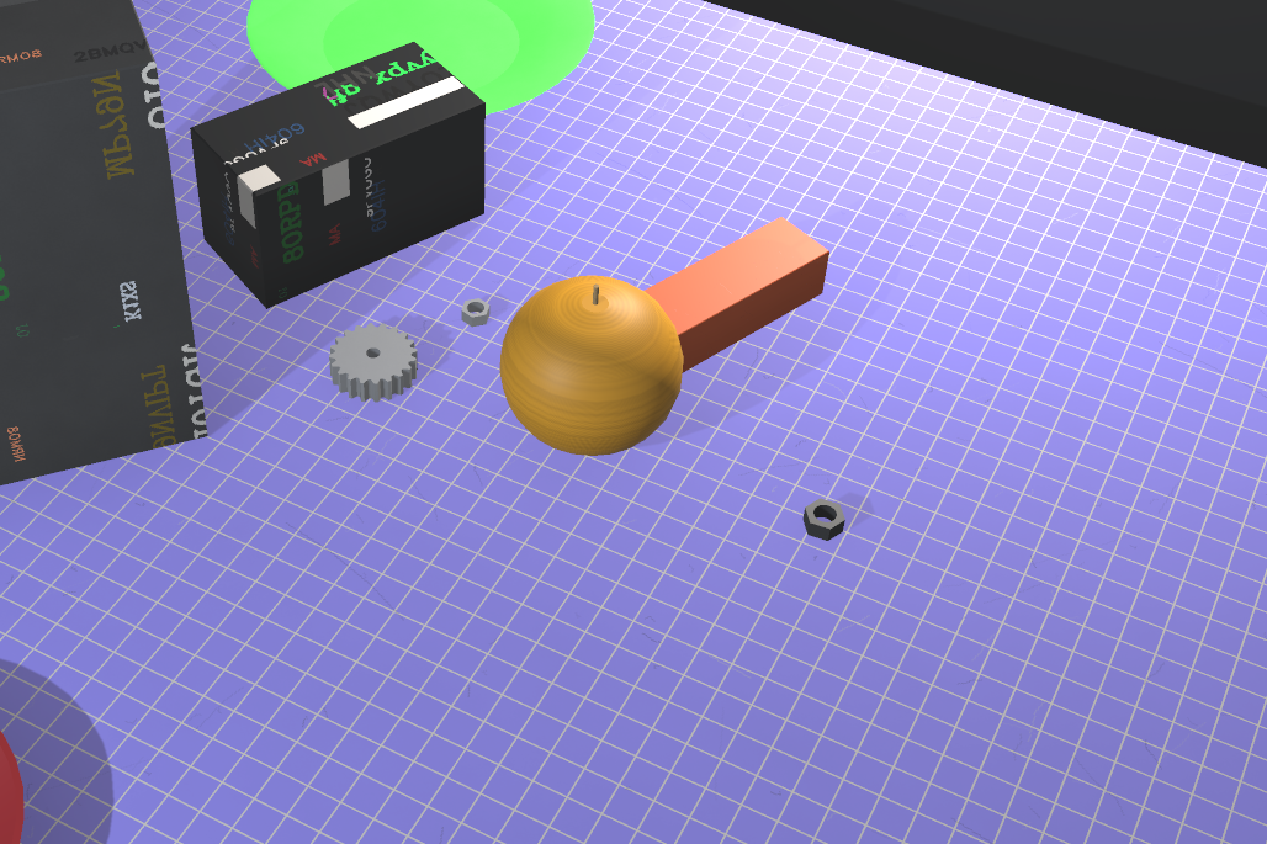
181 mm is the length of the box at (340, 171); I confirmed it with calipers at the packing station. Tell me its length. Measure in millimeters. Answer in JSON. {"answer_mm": 181}
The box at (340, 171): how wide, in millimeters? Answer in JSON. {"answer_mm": 113}
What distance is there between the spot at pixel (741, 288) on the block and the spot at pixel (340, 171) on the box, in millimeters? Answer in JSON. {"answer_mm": 237}
